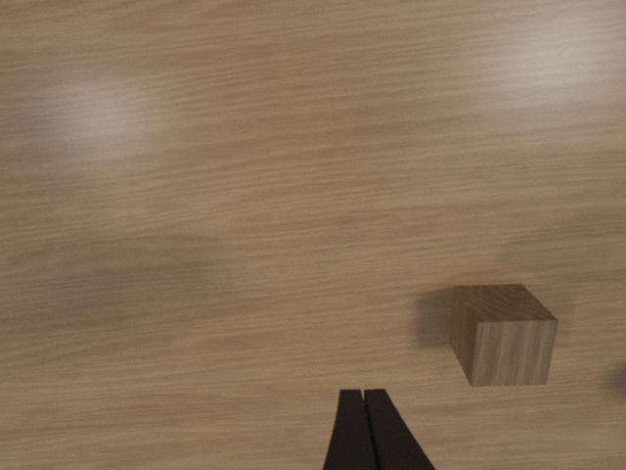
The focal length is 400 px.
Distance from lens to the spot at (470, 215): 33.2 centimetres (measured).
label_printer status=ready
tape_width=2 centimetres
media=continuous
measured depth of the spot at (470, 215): 33.2 centimetres.
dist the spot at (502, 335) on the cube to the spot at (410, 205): 12.4 centimetres.
